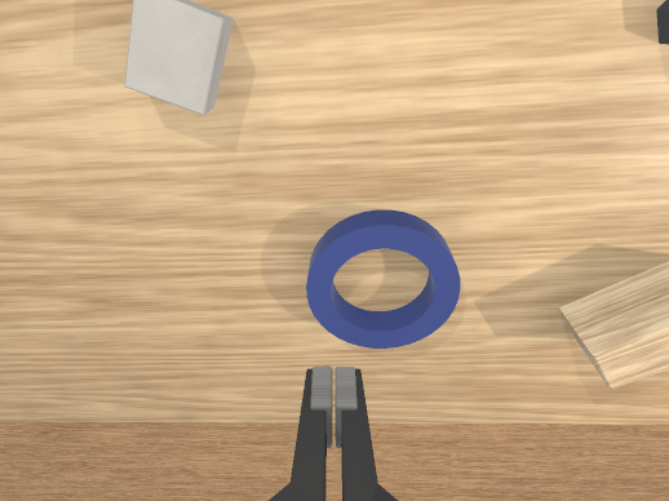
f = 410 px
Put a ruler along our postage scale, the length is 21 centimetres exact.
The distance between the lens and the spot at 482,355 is 36.5 centimetres.
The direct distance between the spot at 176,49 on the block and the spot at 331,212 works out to 14.1 centimetres.
